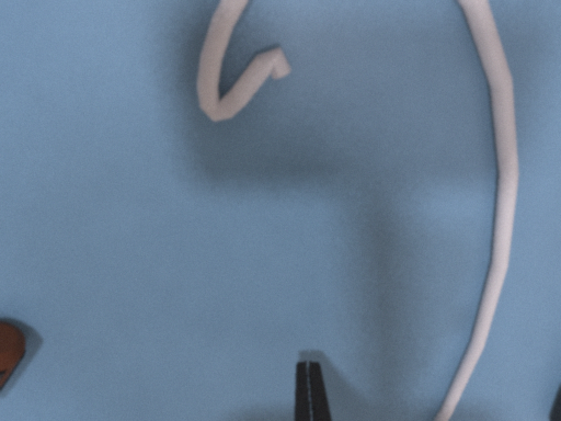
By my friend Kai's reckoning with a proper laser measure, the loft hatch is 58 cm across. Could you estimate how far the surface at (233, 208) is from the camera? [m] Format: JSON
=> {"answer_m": 0.103}
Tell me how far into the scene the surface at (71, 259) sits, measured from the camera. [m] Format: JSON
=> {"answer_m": 0.111}
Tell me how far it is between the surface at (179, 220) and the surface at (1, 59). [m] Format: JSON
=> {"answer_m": 0.049}
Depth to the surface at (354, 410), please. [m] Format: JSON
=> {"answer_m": 0.162}
